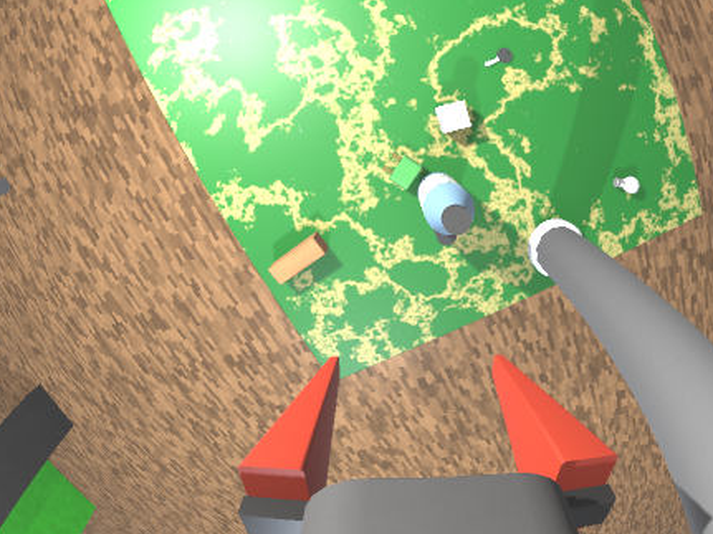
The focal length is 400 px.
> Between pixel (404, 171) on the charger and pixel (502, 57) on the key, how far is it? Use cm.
21.5
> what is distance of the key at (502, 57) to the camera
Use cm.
48.2
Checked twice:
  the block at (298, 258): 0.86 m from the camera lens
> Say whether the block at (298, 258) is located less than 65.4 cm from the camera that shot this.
Nope.
